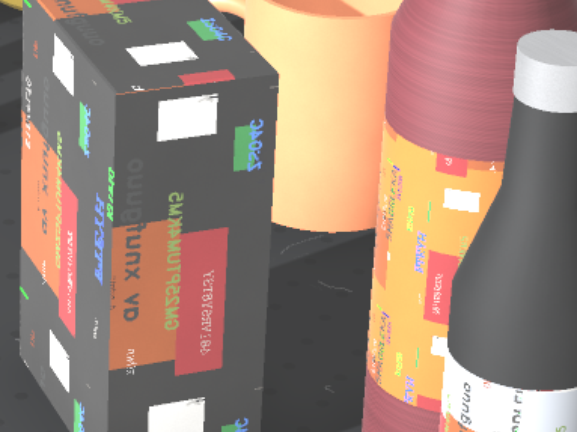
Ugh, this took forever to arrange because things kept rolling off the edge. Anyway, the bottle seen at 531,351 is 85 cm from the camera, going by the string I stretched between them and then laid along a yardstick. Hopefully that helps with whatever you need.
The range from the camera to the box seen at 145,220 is 93.6 cm.
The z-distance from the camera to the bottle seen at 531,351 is 85 cm.
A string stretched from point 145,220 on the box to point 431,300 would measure 9.6 cm.
